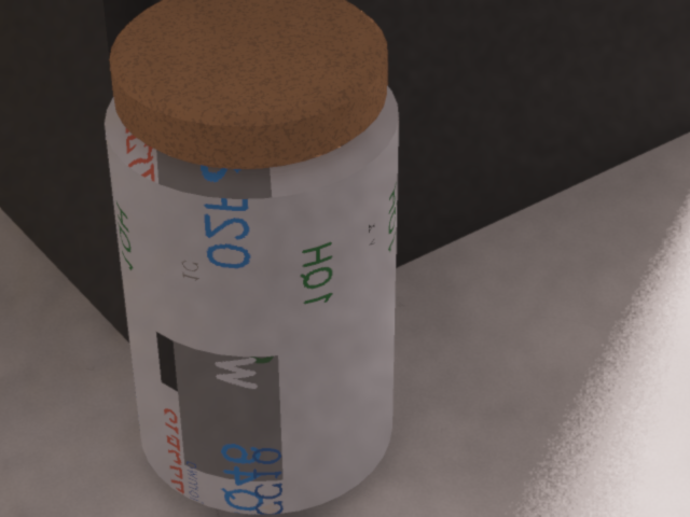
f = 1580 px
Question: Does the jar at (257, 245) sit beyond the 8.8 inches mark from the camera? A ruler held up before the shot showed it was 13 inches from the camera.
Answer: Yes

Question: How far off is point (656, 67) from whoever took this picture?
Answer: 19.4 inches

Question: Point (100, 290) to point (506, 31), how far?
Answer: 5.3 inches

